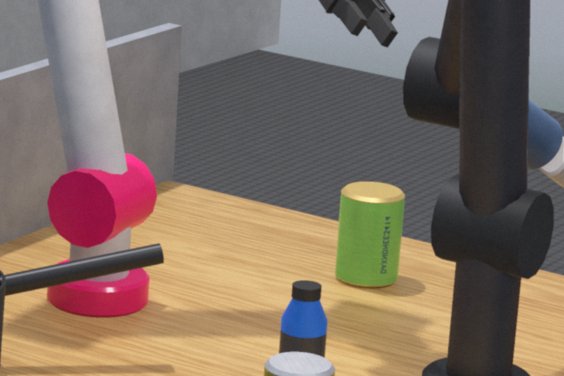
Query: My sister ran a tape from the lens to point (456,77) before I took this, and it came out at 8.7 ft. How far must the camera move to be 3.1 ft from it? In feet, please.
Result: 5.6 ft
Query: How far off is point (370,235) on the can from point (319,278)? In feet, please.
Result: 0.3 ft
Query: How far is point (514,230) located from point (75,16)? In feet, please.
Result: 1.8 ft
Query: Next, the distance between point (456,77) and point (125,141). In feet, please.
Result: 2.4 ft
